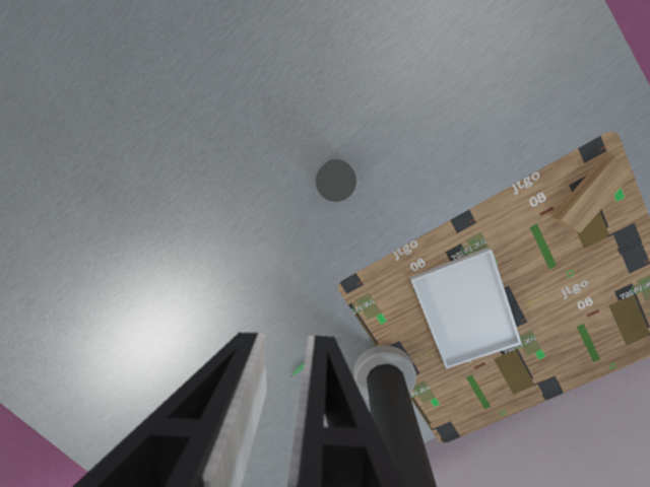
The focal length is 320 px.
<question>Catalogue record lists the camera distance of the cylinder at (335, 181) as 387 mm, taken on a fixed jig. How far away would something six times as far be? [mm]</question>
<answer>2322 millimeters</answer>
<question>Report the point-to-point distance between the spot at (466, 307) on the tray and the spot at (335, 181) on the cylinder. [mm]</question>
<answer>292 millimeters</answer>
